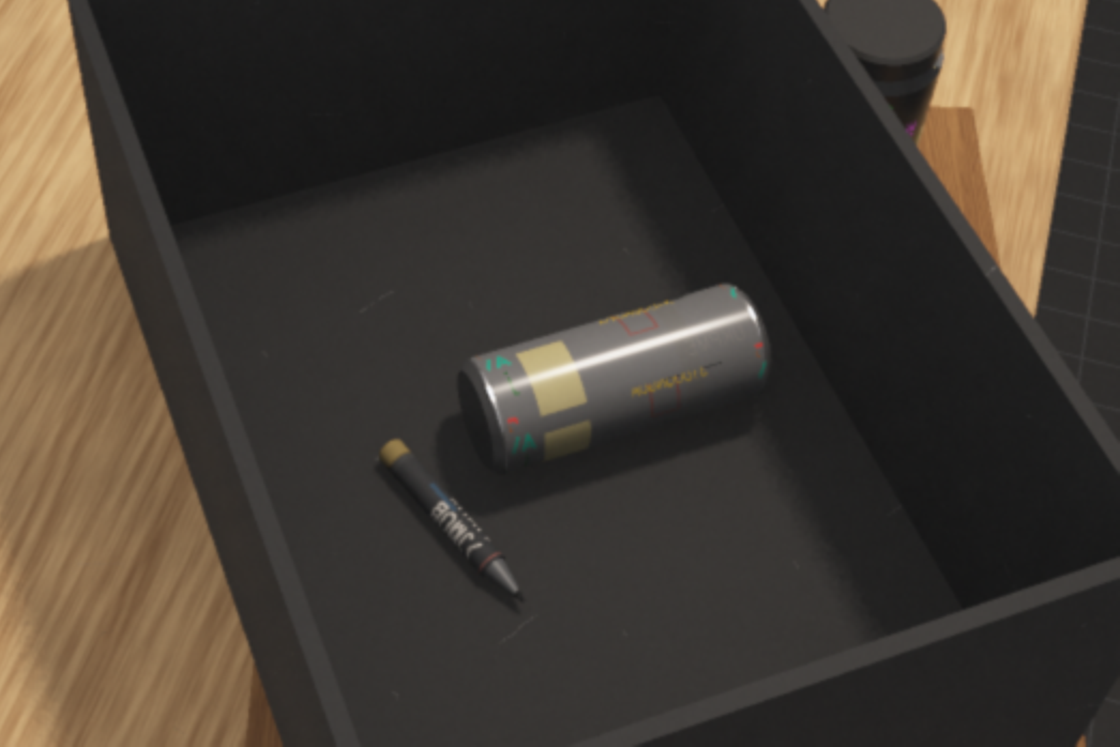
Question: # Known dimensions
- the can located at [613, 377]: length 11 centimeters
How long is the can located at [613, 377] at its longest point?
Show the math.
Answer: True span = 11.0 cm (your figure)
No estimate is needed, so the answer is 11.0 cm.
